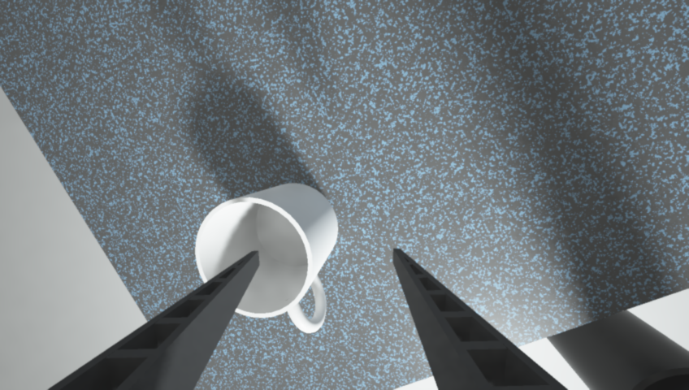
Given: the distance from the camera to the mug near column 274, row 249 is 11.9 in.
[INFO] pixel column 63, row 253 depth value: 67 in
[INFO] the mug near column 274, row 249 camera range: 11.9 in
